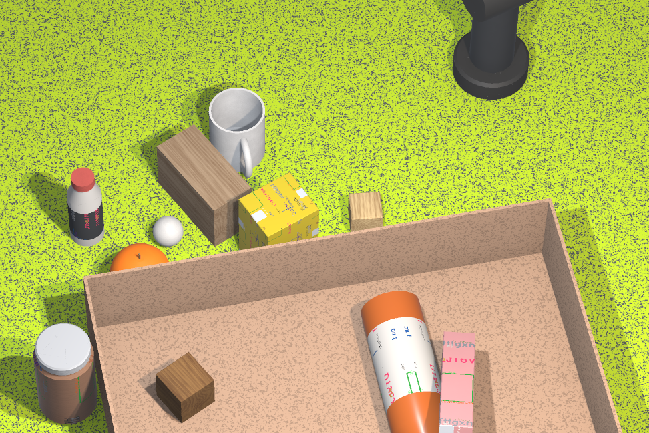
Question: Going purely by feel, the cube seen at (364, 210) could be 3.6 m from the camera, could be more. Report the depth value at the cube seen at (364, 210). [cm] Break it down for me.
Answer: True size ≈ 4.2 cm
Edge pixels: (348, 212), (381, 209)
Apparent size = sqrt((381 - 348)^2 + (212 - 209)^2) = 33 px
Focal length ≈ 3180 px
Depth = focal length * true size / apparent size = 3180 * 4.2 / 33 = 404.7 cm
